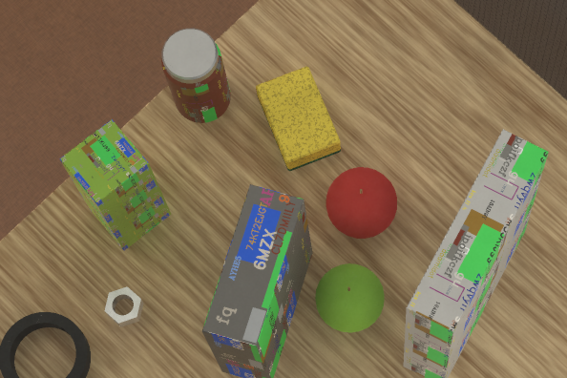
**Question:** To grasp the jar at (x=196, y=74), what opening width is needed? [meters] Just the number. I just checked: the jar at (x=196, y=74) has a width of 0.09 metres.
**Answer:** 0.09

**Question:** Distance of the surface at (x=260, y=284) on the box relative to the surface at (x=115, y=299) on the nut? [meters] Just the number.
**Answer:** 0.37

